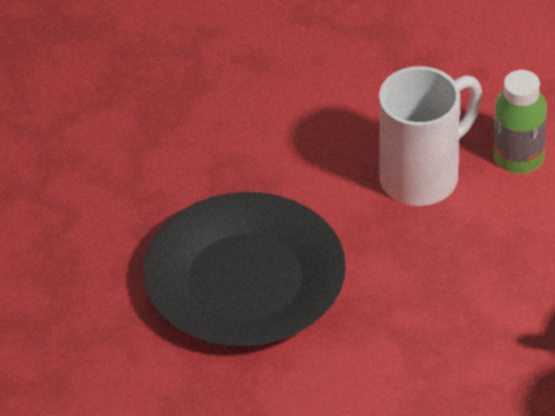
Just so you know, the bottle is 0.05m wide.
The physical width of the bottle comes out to 0.05m.
